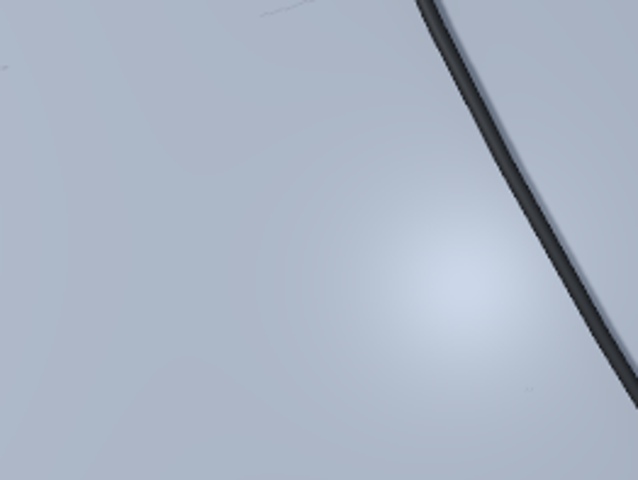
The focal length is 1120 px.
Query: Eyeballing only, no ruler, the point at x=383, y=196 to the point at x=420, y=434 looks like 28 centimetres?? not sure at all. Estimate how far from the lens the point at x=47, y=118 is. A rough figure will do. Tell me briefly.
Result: About 22 centimetres.
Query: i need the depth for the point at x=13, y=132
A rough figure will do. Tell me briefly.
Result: Close to 22 centimetres.
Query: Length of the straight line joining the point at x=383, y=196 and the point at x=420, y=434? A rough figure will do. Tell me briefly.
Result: It's about 5 centimetres.
